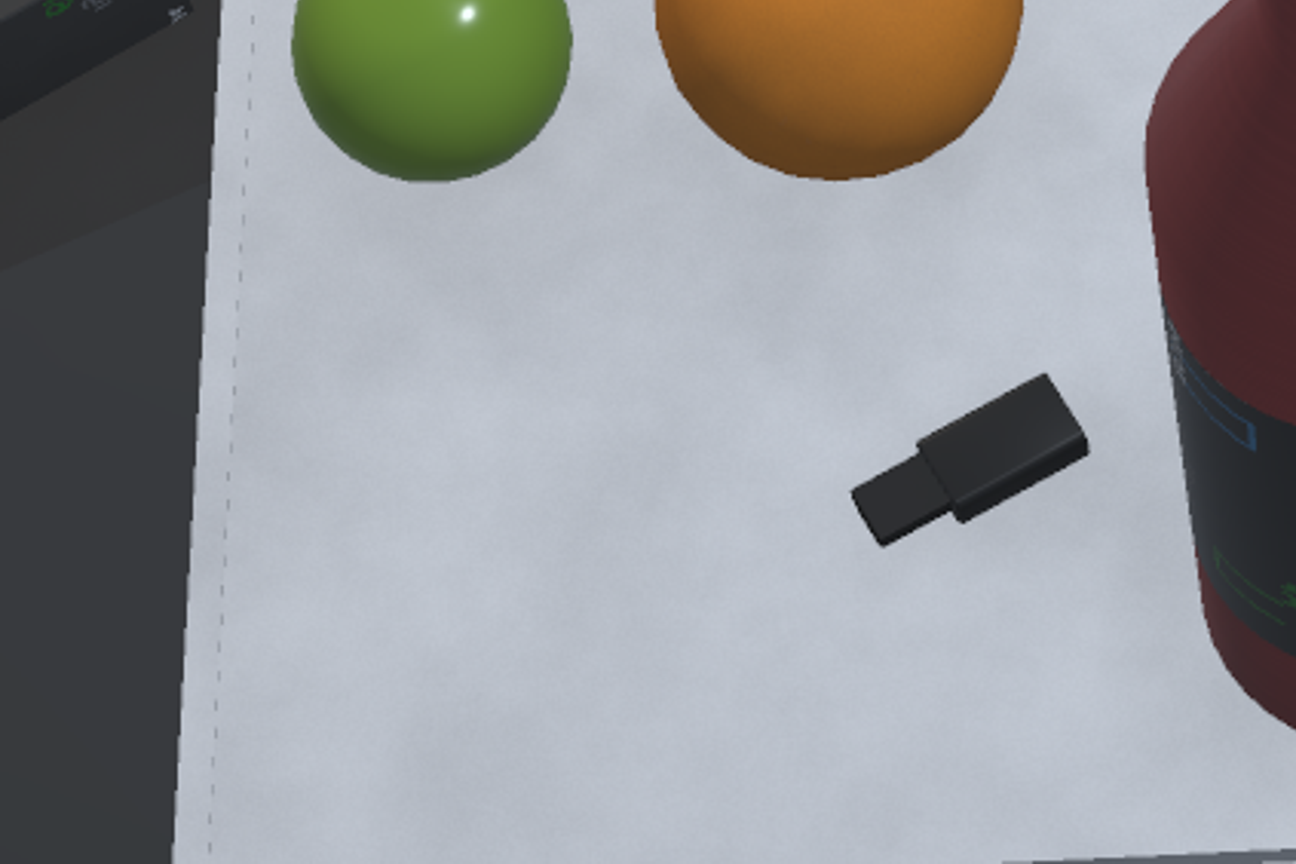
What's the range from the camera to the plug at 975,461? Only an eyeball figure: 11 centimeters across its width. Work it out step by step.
Real size ≈ 1.9 cm
Endpoints: (947, 428), (989, 506)
Apparent size = √((989 - 947)² + (506 - 428)²) = 89 px
Focal length ≈ 5320 px
Distance from the camera = focal length × real size / apparent size = 5320 × 1.9 / 89 = 113.6 cm
